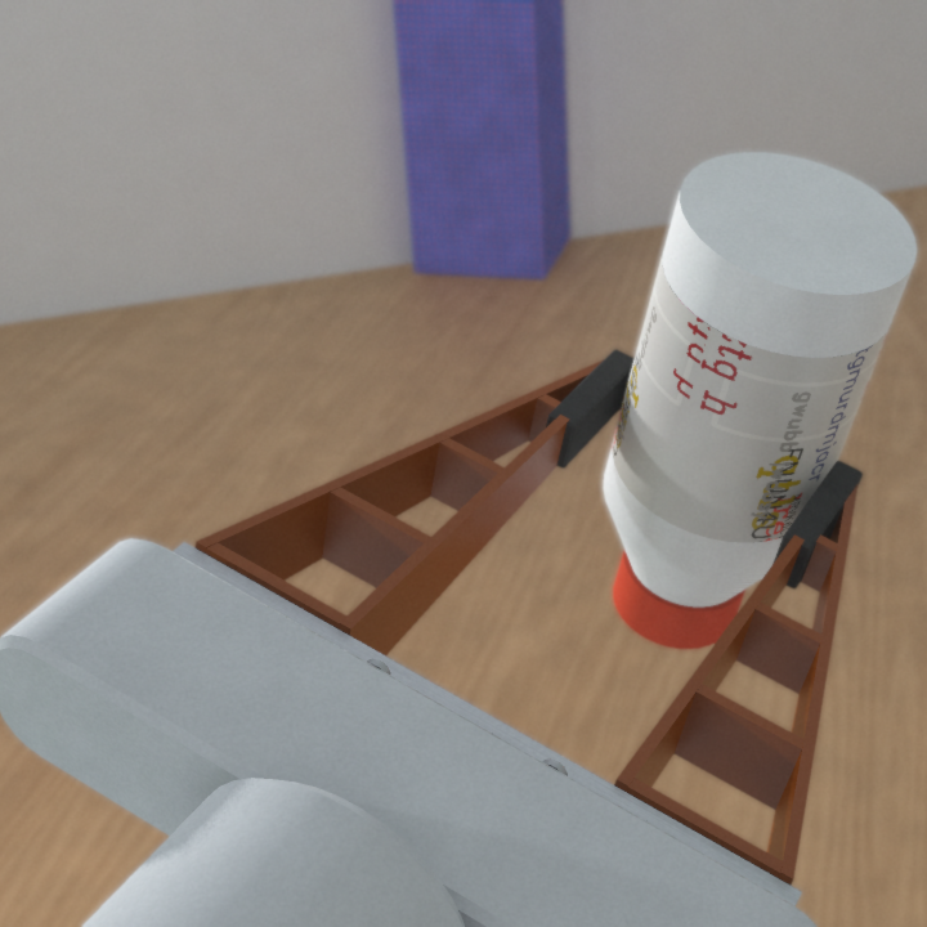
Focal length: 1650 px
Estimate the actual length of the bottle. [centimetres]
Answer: Approx. 12 centimetres.
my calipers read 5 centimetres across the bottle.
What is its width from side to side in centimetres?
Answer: 5 centimetres.
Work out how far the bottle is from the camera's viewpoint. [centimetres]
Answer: Approx. 35 centimetres.
